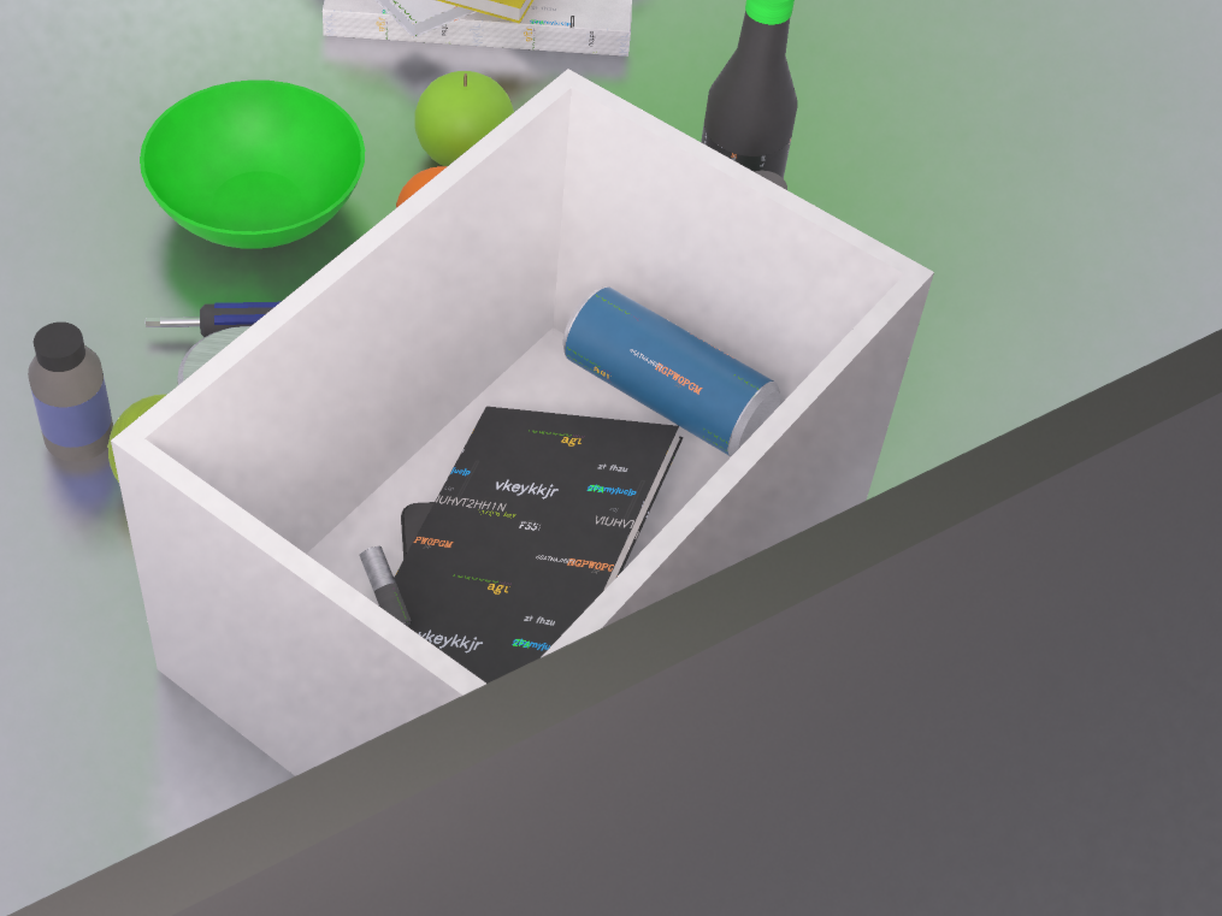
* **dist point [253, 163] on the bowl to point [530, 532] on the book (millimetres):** 413
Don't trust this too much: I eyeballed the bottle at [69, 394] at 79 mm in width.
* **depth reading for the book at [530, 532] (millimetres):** 1172
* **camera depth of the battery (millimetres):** 1146
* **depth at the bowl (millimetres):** 1422
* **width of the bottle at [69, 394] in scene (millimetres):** 43
